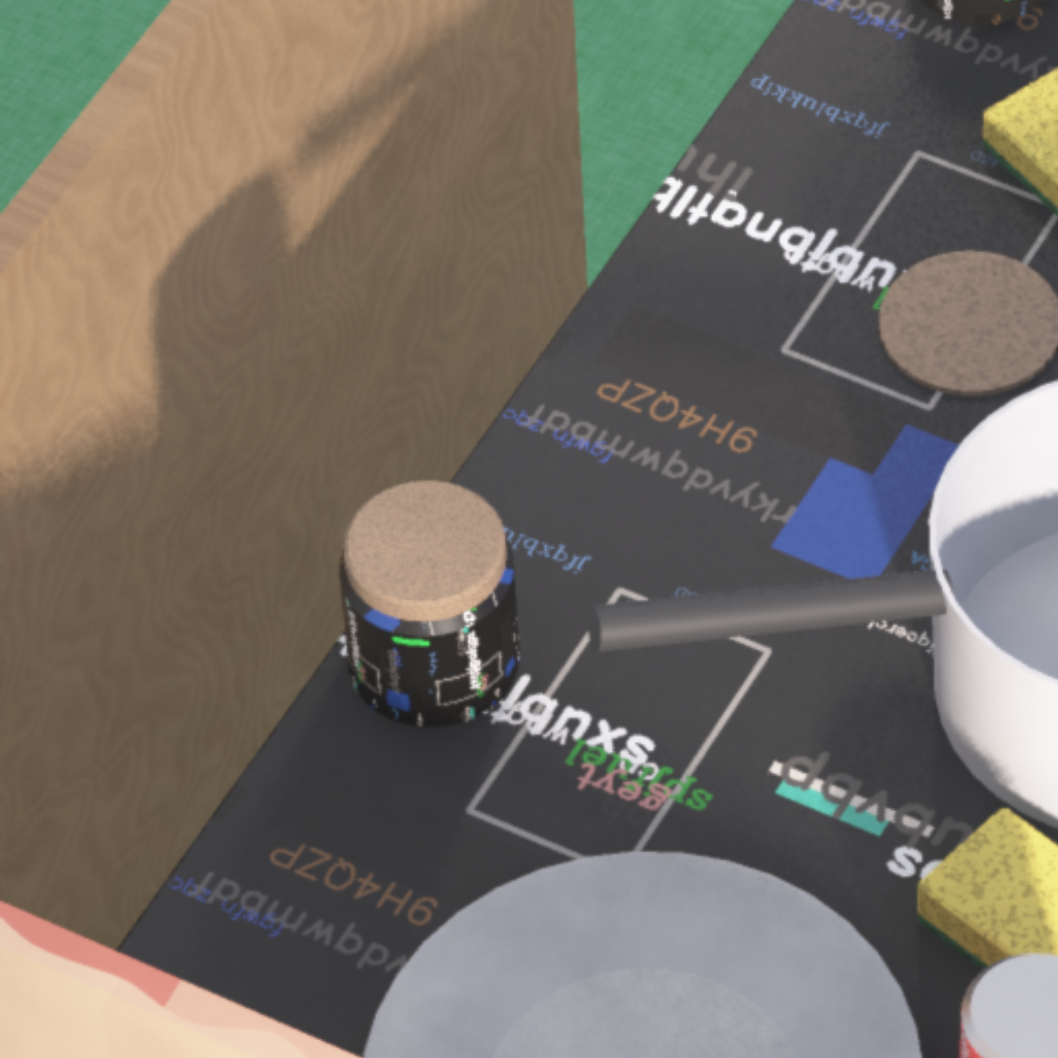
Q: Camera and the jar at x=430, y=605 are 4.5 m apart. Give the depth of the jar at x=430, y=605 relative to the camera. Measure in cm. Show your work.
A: Depth: about 450.0 cm, as given
Answer: 450.0 cm
